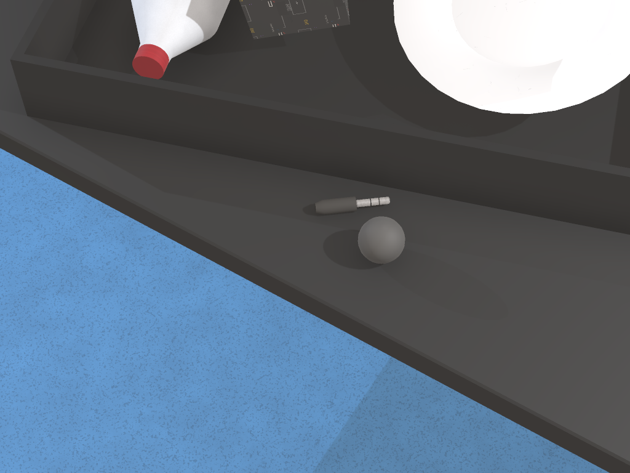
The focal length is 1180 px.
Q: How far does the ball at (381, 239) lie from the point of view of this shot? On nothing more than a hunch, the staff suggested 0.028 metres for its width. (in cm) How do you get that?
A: Physical span ≈ 3.8 cm
Opposite edges: (358, 239), (404, 239)
Span in the image = 404 − 358 = 46 px
Depth = focal length × physical span / span in the image = 1180 × 3.8 / 46 = 97.5 cm
